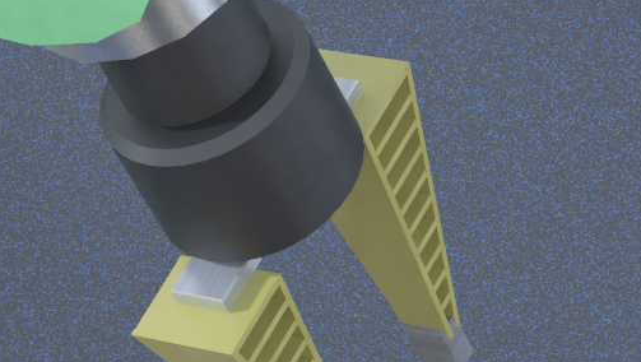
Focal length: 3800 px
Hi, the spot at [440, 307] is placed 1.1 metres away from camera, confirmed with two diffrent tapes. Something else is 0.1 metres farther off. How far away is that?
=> 1.2 metres
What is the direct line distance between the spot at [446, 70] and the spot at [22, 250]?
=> About 0.283 metres
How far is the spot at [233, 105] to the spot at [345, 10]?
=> About 1.327 metres
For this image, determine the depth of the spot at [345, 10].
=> About 2.316 metres
